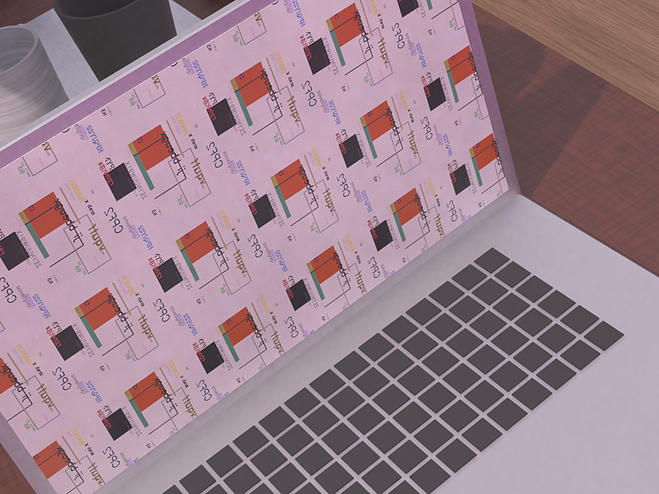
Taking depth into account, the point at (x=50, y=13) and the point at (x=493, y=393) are 65.8 centimetres apart.
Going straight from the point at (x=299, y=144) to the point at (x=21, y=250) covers 16.6 centimetres.
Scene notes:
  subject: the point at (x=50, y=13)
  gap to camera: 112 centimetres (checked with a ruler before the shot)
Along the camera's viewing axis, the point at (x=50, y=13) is 112 centimetres out.
